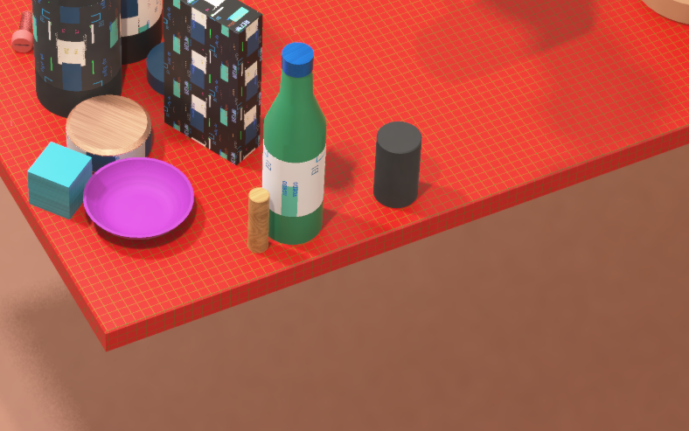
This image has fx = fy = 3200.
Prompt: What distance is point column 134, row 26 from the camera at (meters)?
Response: 3.26

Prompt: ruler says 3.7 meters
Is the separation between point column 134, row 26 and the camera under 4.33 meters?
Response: yes

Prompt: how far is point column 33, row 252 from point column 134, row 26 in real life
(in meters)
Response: 1.13

